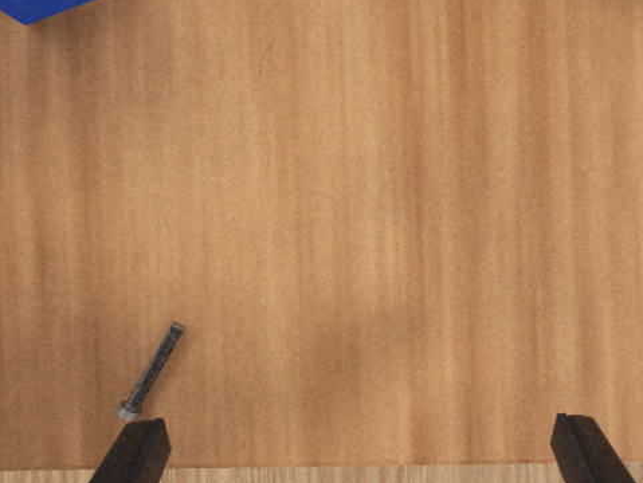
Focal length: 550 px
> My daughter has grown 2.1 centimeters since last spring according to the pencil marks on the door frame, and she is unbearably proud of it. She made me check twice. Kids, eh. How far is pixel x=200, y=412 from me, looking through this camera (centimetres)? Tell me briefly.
Approximately 15.4 centimeters.
